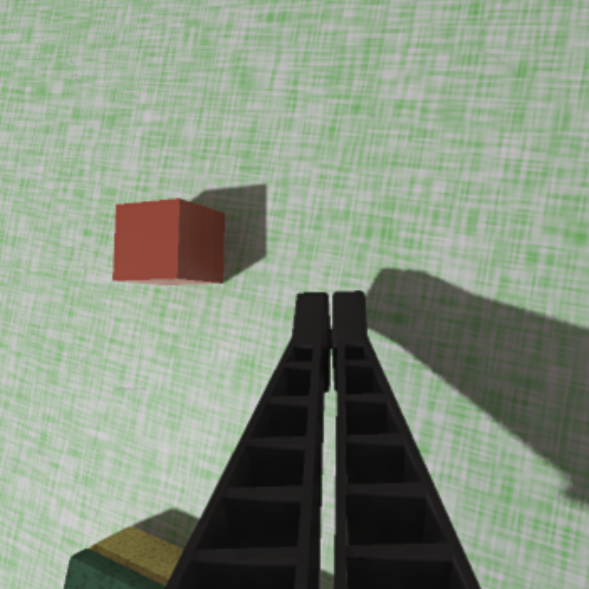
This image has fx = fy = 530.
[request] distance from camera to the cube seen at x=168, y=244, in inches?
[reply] 6.5 in.
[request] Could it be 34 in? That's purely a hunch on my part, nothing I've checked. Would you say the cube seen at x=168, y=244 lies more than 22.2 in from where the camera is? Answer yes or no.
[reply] No.
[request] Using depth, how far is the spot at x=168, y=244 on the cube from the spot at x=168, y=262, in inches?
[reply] 0.2 in.
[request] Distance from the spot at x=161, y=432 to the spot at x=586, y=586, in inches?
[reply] 5.4 in.
